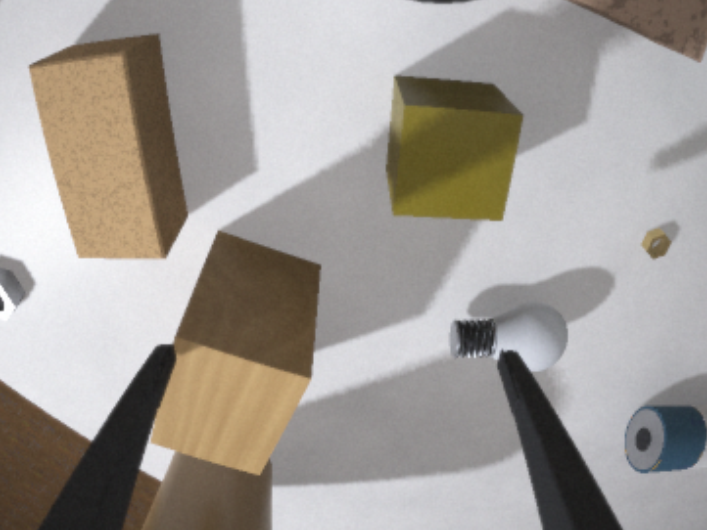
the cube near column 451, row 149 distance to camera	12.5 cm
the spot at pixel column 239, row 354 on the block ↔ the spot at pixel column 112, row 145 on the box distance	6.4 cm
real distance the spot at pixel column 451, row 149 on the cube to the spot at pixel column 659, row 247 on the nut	10.6 cm
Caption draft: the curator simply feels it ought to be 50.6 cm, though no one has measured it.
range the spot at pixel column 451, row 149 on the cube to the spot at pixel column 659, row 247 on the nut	10.6 cm
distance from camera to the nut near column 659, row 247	17.6 cm
